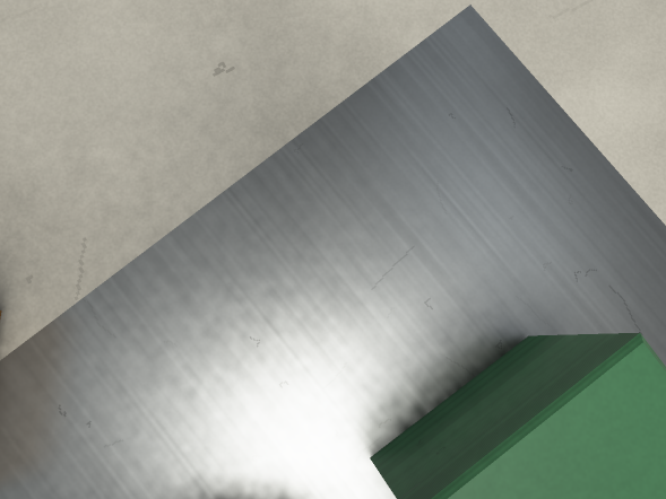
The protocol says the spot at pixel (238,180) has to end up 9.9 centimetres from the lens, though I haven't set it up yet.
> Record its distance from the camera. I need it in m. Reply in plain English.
It's roughly 0.131m from the lens.
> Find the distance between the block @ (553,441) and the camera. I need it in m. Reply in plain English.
Depth: 0.083m.
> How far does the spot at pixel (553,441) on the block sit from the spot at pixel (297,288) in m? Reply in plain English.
Around 0.063m, point to point.
